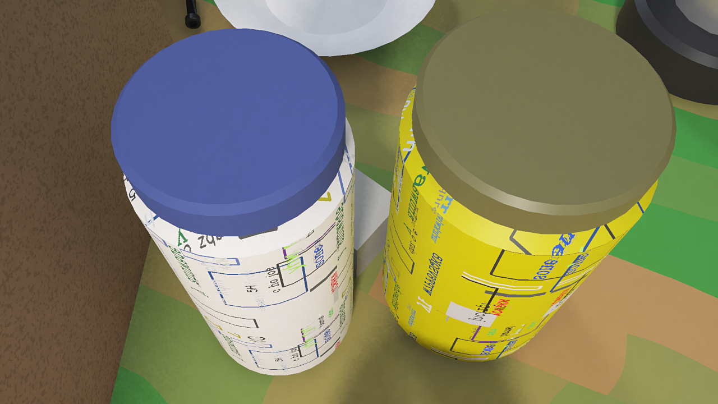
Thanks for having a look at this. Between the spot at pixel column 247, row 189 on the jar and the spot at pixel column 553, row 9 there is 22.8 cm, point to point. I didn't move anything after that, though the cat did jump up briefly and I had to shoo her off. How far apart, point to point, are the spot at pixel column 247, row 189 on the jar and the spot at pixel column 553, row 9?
Based on your figure, 22.8 cm.
